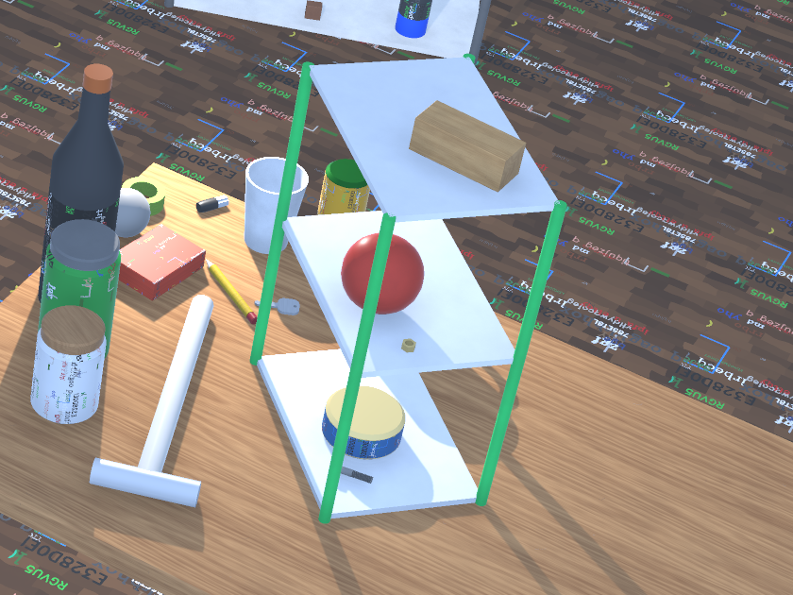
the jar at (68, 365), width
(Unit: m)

0.07 m

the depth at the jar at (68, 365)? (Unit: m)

2.5 m

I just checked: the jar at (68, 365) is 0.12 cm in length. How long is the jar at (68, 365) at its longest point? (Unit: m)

I think there's been a mix-up: it looks like 0.12 m, not 0.12 cm.

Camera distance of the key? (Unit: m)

2.76 m

